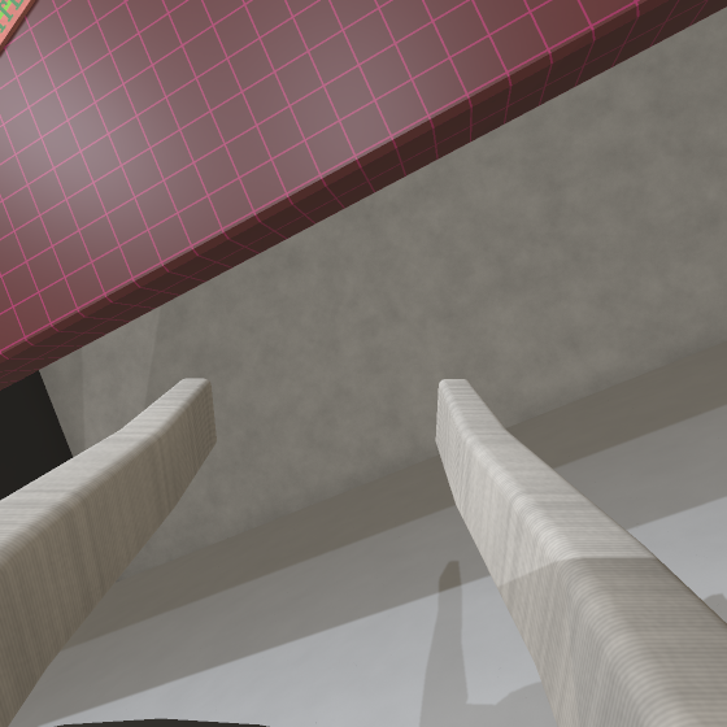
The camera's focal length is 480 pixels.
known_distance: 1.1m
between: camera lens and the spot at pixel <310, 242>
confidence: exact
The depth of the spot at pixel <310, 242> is 1.1m.
